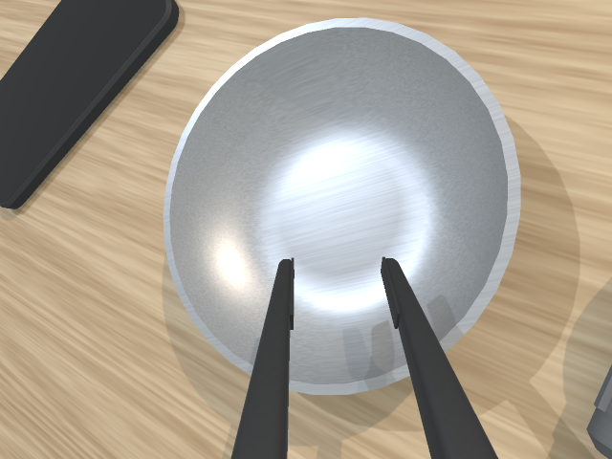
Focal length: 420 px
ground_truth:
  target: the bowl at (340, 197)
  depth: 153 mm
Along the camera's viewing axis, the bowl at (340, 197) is 153 mm out.
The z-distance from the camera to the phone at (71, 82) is 214 mm.
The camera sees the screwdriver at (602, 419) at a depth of 107 mm.
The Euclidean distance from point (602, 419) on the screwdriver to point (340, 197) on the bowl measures 98 mm.
